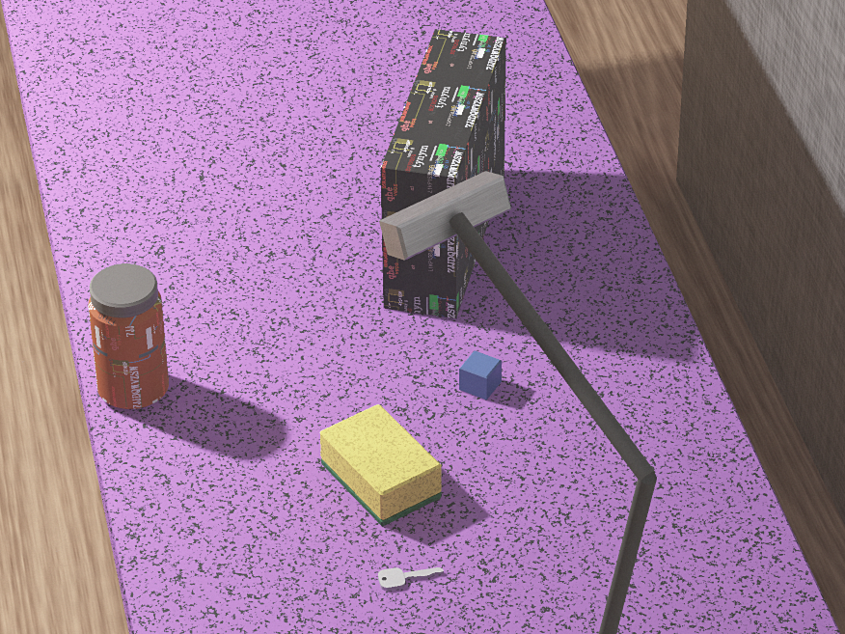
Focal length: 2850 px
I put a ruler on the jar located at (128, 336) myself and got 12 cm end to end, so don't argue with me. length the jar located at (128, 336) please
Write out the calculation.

Physical size = 12.0 cm (your figure)
So the length is 12.0 cm.
